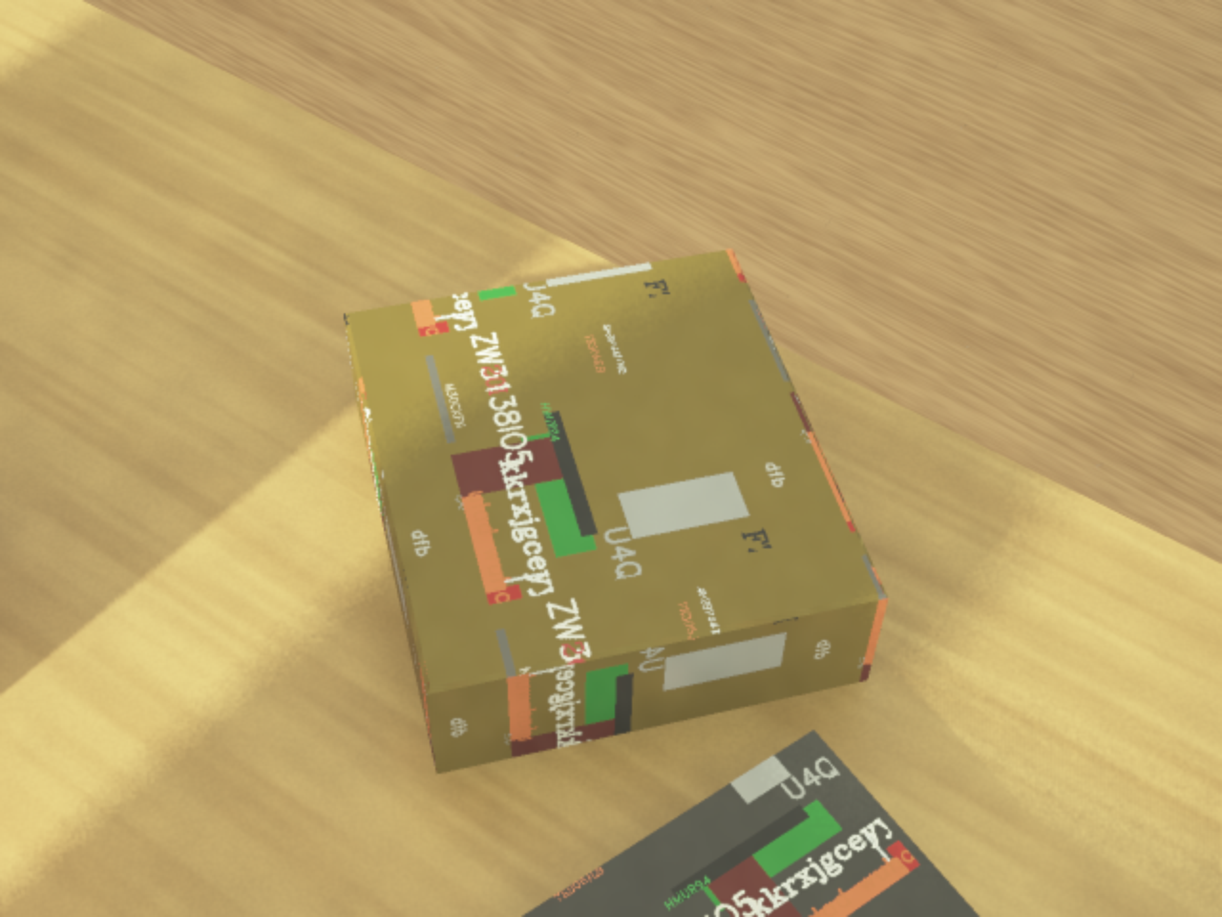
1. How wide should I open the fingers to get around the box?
3.1 in
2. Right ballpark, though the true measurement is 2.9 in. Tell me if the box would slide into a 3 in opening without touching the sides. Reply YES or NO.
YES
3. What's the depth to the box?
10.6 in
